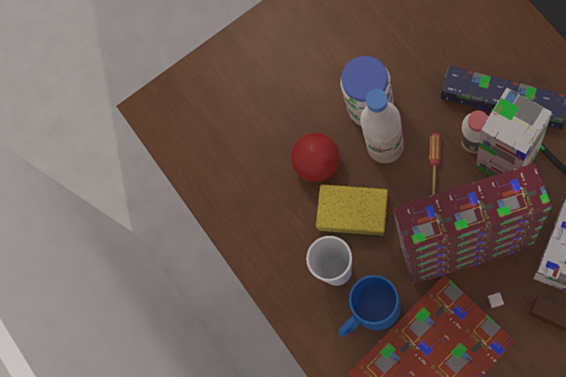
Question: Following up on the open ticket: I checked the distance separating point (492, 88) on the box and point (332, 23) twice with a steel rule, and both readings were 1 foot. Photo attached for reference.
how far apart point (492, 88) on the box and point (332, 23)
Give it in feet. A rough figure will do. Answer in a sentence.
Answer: Between point (492, 88) on the box and point (332, 23), the distance is 1 foot.

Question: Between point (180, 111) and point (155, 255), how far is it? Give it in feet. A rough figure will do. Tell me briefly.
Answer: The 3D distance between point (155, 255) and point (180, 111) comes to 2 feet.

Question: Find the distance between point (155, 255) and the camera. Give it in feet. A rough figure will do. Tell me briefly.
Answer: In camera coordinates, point (155, 255) has a depth of 8 feet.

